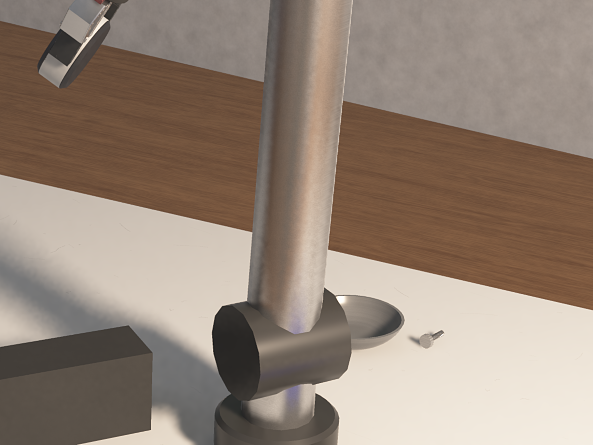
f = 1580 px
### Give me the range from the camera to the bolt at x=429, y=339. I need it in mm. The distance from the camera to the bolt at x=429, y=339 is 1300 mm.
1300 mm.

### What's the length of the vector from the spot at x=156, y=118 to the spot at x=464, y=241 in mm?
934 mm.

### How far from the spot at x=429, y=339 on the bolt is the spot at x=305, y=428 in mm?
216 mm.

